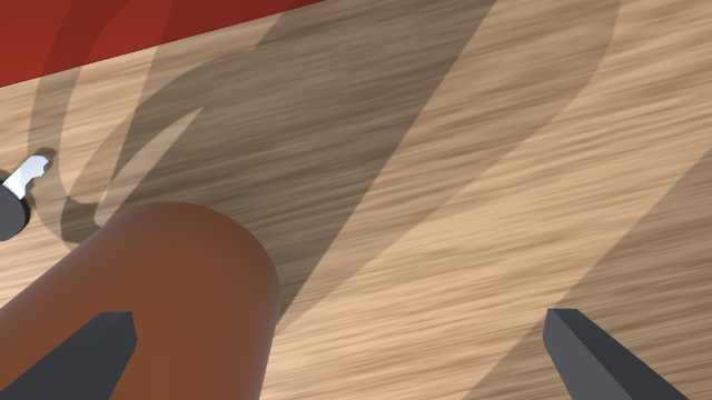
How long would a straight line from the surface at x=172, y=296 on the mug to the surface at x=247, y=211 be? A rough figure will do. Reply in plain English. approx 2 inches
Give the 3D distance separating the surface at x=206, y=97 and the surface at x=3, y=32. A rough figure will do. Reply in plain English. About 3 inches.
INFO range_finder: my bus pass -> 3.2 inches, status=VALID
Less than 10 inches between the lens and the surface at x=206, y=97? Yes.
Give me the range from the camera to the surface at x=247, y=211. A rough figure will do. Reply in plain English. That's 7 inches.
